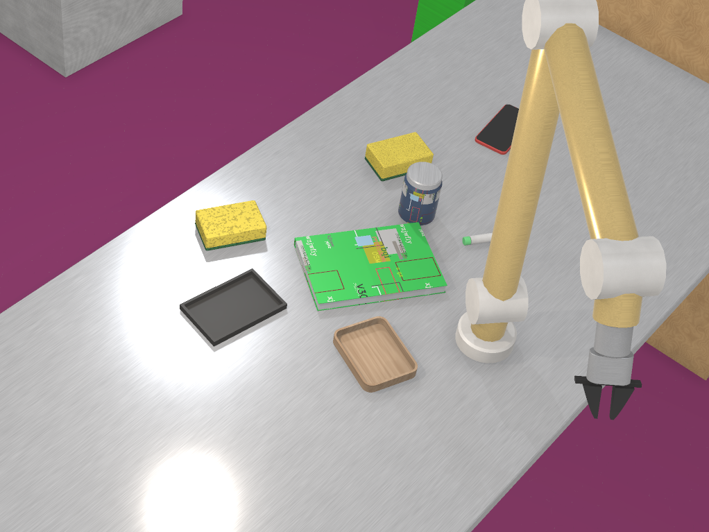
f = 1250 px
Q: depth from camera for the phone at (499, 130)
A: 8.3 feet
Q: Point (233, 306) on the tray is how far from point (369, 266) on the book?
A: 0.8 feet
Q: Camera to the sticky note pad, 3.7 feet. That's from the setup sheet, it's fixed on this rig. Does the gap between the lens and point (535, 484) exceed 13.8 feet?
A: no
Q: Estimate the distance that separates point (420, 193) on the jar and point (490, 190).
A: 0.7 feet
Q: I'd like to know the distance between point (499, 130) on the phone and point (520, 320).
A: 2 feet
